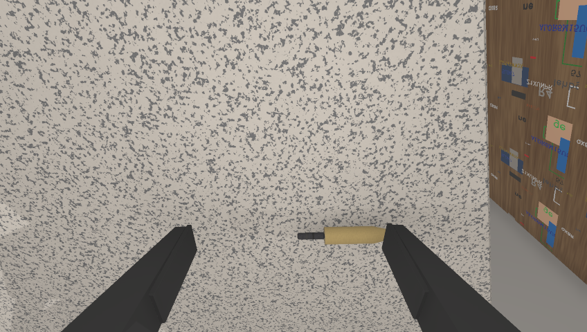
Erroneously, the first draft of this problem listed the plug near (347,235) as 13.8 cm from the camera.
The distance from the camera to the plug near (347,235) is 12.3 cm.
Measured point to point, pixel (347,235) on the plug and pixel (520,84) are 63.5 cm apart.
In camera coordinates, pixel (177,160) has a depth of 11.1 cm.
